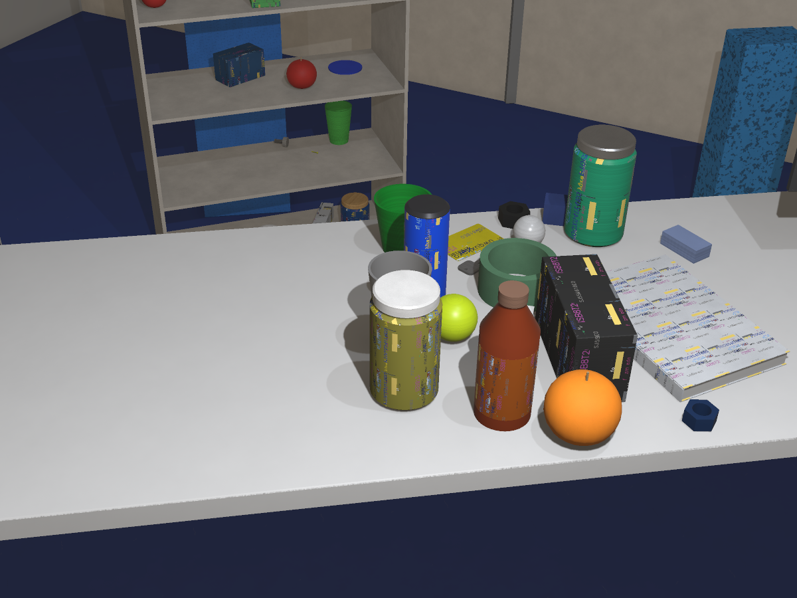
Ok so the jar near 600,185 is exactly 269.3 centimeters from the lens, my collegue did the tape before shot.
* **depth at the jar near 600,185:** 269.3 centimeters
